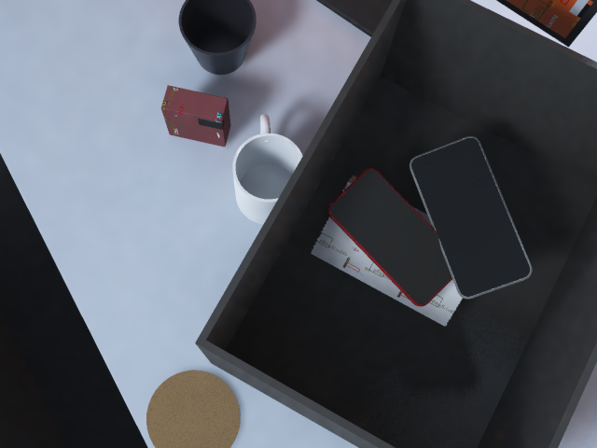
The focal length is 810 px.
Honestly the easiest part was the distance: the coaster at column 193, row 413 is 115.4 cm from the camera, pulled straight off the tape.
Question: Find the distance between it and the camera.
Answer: 115.4 cm

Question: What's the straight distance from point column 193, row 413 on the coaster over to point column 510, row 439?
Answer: 43.4 cm

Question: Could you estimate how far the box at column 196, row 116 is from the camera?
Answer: 115.4 cm

